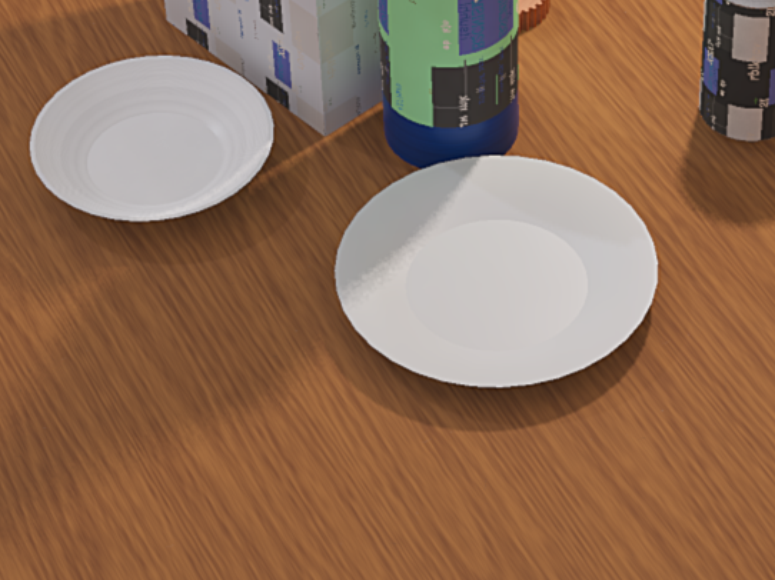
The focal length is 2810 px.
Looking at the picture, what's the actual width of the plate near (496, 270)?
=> Approximately 0.6 feet.
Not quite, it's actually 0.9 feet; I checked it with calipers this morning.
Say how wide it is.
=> The answer is 0.9 feet.
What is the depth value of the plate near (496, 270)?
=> That's 8 feet.
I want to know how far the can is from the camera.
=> Depth: 8.1 feet.
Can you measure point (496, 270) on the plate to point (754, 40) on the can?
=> It comes to 1 foot.
